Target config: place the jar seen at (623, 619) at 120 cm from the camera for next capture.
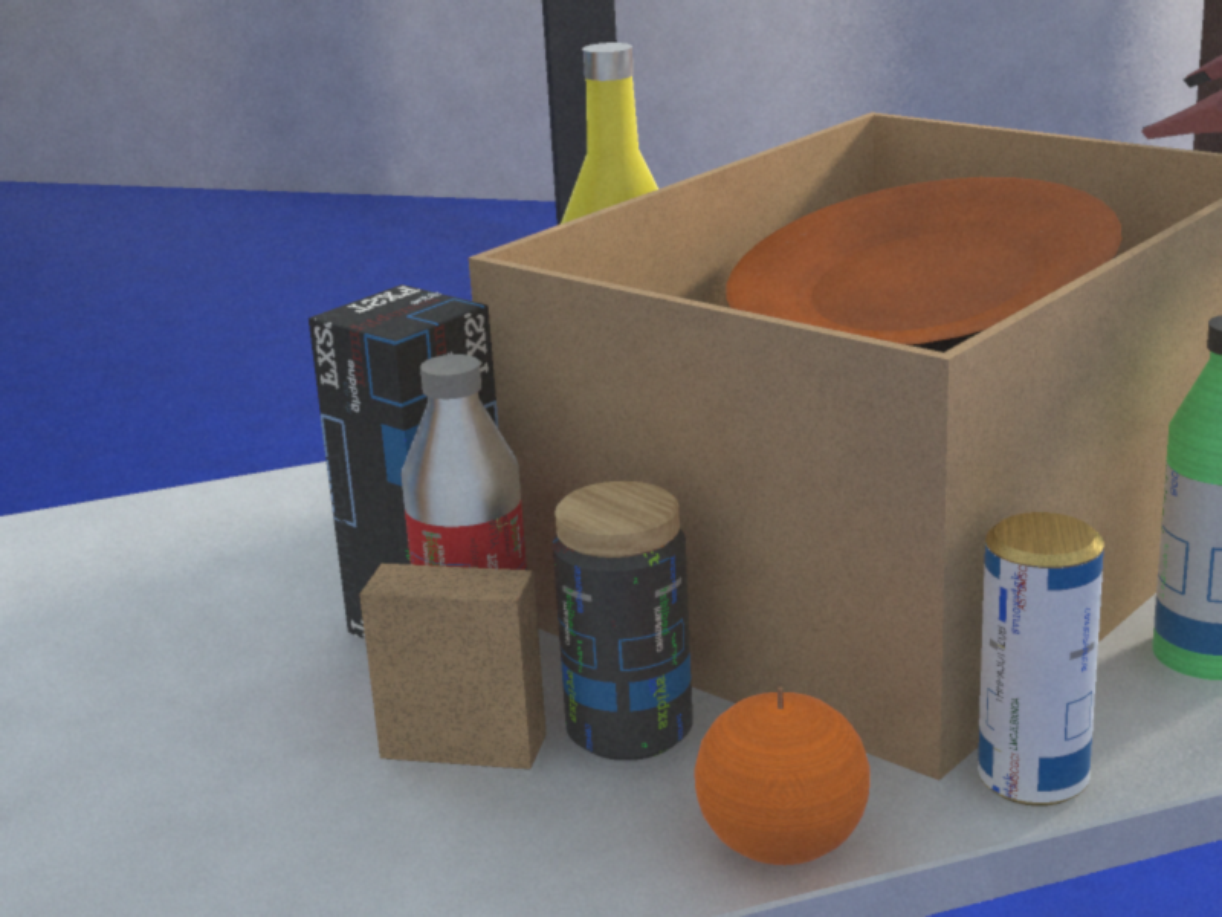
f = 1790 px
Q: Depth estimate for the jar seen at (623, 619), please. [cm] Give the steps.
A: Real span ≈ 14.1 cm
Endpoints: (615, 481), (630, 760)
Apparent span = sqrt((630 - 615)^2 + (760 - 481)^2) = 279 px
Distance = focal length * real span / apparent span = 1790 * 14.1 / 279 = 90.5 cm
